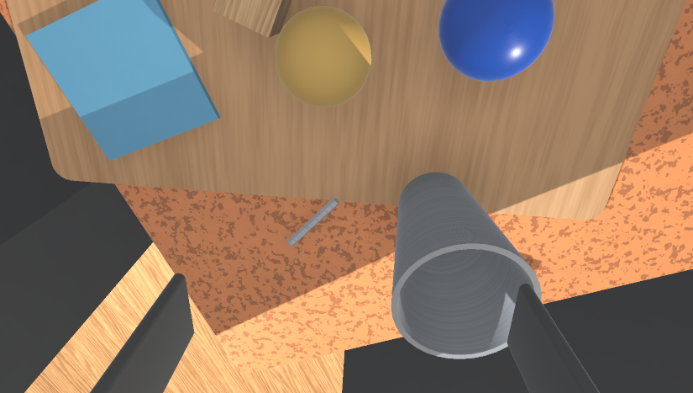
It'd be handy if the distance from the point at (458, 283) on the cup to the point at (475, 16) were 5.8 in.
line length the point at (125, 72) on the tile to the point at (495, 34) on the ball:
8.6 in
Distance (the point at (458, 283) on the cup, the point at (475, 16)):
6 in
